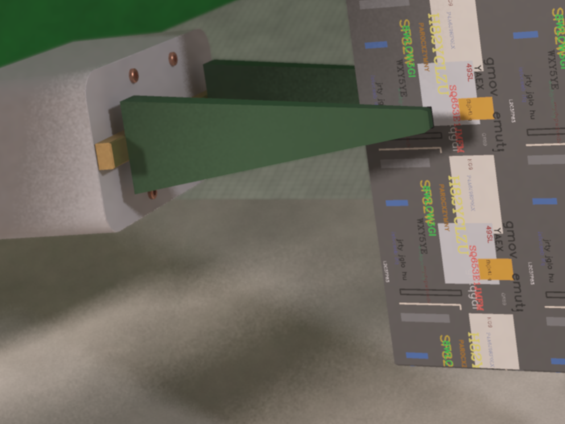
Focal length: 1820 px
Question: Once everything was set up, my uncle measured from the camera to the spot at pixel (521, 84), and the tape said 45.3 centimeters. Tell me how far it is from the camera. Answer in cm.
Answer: 45.3 centimeters.

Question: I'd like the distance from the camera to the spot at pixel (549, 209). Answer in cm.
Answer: 45.8 centimeters.

